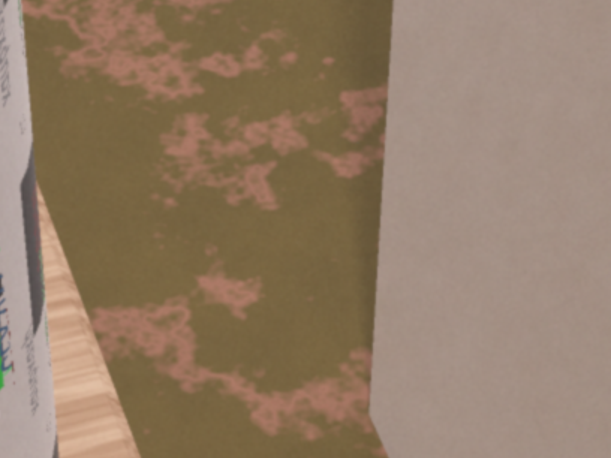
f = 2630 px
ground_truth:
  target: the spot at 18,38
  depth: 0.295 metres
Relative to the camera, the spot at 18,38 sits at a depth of 0.295 metres.
